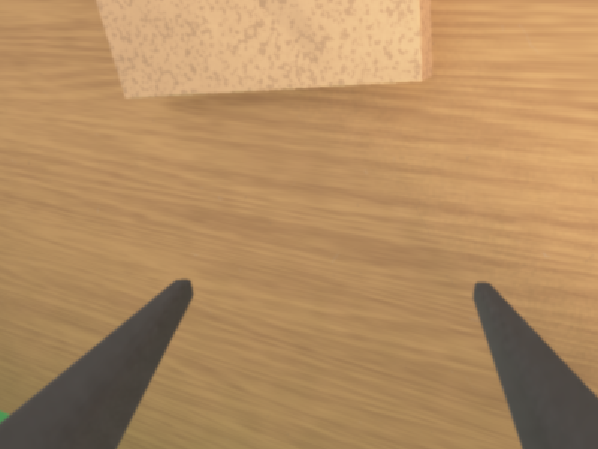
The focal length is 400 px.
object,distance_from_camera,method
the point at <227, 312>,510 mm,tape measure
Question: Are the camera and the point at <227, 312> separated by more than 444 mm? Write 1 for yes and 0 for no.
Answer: 1

